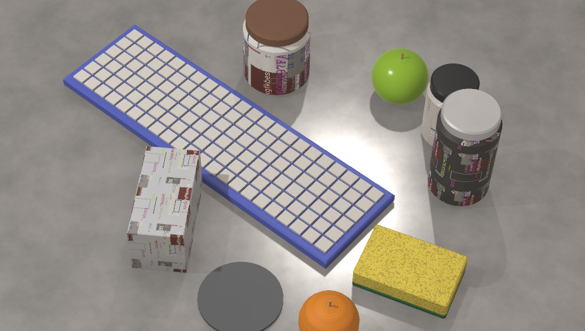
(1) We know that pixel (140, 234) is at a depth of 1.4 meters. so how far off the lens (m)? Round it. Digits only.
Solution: 1.4
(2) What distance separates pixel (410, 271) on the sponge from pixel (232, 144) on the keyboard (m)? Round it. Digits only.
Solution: 0.3
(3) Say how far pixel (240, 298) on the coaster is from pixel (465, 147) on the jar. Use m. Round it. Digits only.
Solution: 0.3
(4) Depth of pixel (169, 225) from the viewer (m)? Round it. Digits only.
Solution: 1.4
